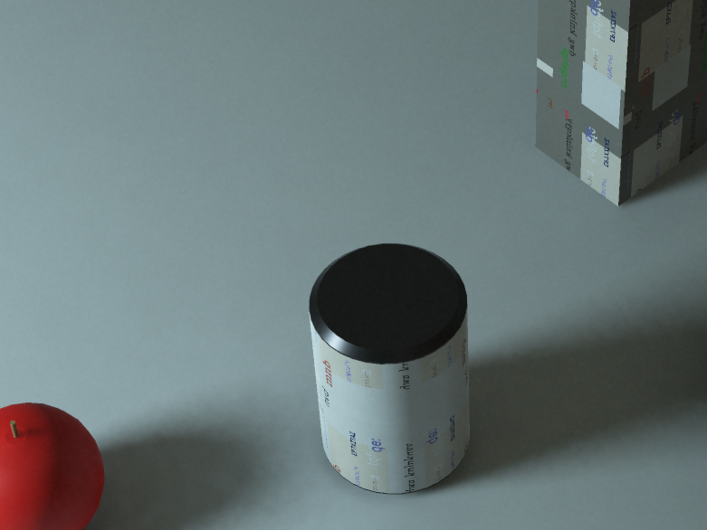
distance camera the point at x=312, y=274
114.9cm
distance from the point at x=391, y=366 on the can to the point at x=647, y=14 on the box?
24.3cm
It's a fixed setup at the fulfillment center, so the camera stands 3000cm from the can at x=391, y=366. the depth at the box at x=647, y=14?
107.7cm
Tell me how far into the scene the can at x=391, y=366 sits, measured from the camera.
I think there's been a mix-up: it looks like 97cm, not 3000cm.
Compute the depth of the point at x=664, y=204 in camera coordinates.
117cm
